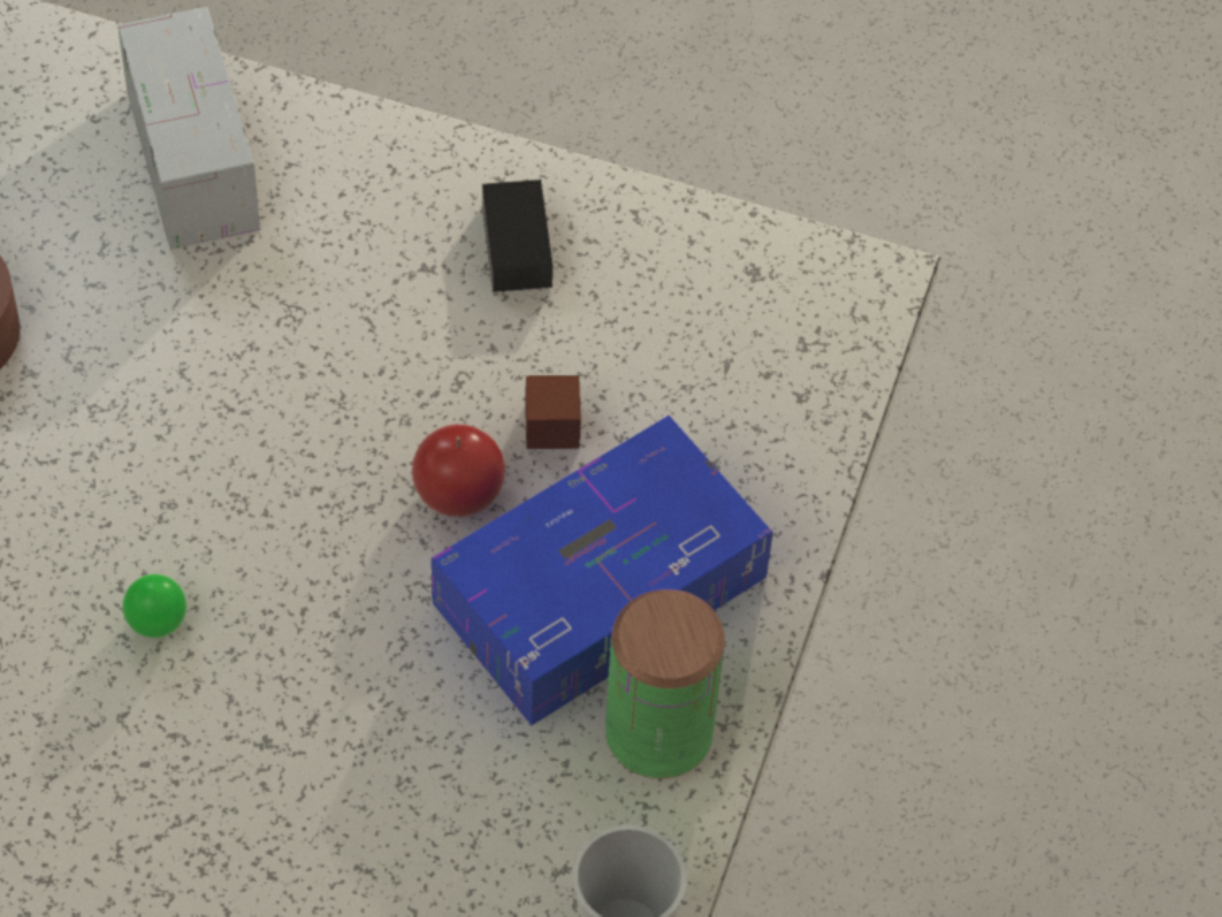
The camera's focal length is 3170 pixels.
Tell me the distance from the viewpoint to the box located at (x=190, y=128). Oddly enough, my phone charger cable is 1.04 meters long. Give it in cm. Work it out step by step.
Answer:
True size: about 15.8 cm
Edge pixels: (160, 17), (220, 239)
Apparent size = sqrt((220 - 160)^2 + (239 - 17)^2) = 230 px
Depth = focal length * true size / apparent size = 3170 * 15.8 / 230 = 217.8 cm
